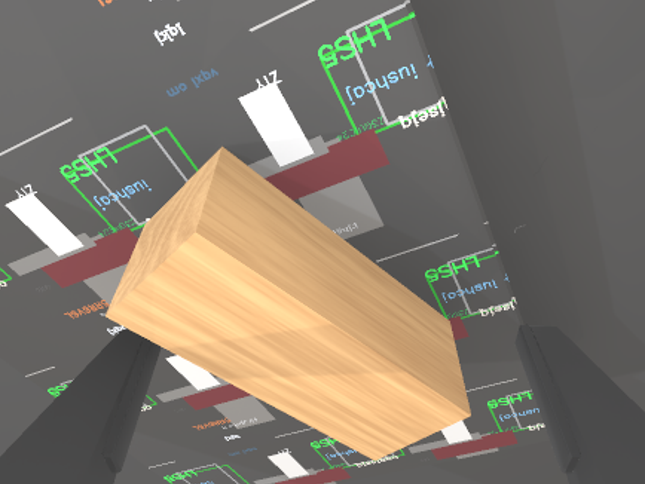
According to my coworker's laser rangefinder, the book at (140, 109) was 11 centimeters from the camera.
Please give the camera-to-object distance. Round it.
No need to estimate: it's 11 centimeters.
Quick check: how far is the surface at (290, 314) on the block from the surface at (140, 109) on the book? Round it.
It comes to 5 centimeters.
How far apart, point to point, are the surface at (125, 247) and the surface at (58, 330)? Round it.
I get 4 centimeters.
